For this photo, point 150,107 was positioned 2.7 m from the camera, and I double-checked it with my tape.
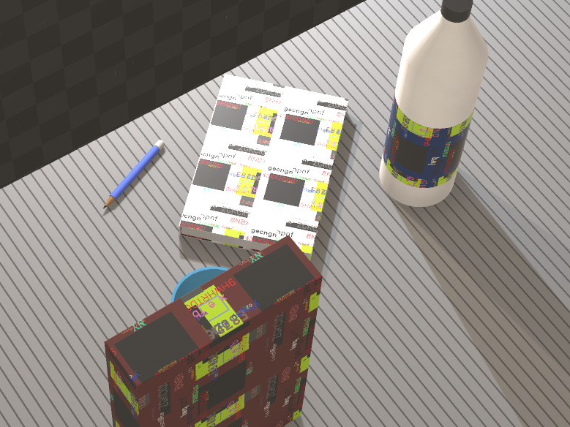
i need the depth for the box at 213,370 1.53 m
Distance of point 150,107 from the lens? 2.7 m
